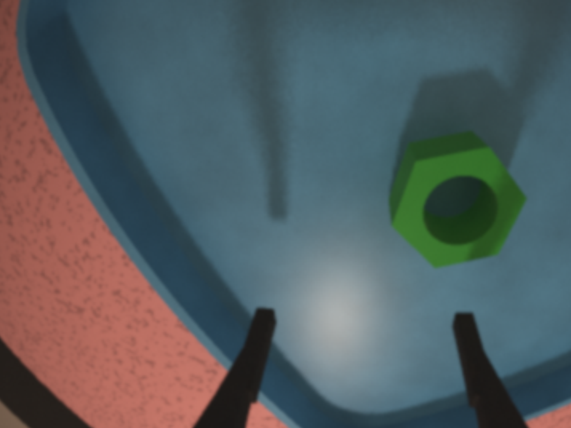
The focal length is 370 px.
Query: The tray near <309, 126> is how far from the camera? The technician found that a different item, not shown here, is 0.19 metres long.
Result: 0.122 metres
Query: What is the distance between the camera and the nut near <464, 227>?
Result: 0.116 metres
